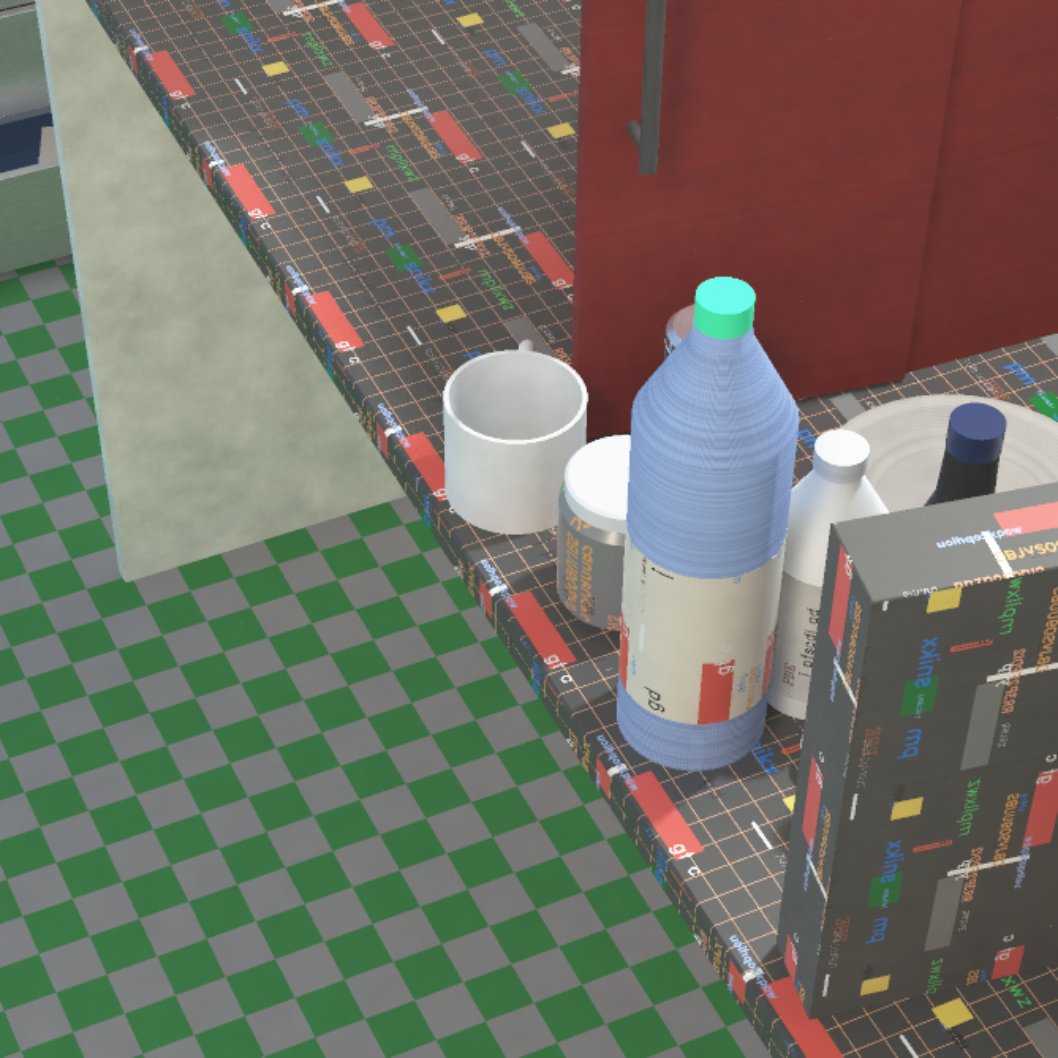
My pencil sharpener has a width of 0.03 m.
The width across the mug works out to 0.09 m.
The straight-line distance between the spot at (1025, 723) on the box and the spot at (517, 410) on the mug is 0.53 m.
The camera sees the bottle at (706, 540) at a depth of 1.37 m.
